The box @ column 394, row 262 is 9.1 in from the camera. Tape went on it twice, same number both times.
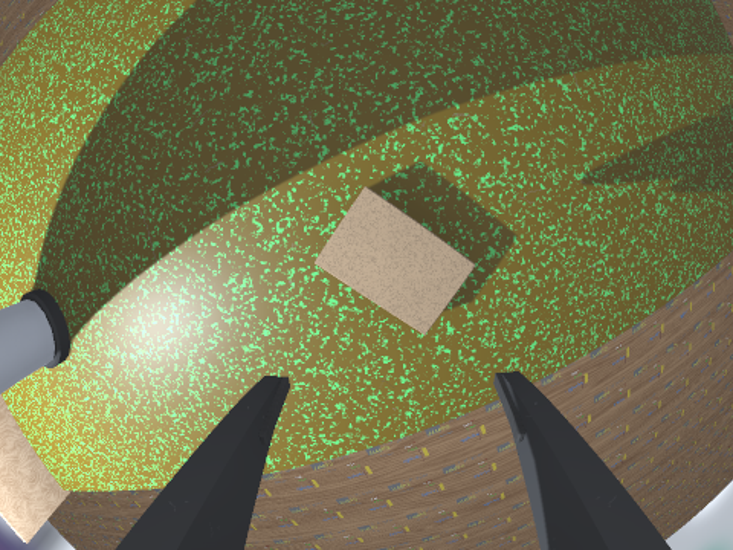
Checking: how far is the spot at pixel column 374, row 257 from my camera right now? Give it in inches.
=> 9.1
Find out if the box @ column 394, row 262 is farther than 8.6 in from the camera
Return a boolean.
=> True
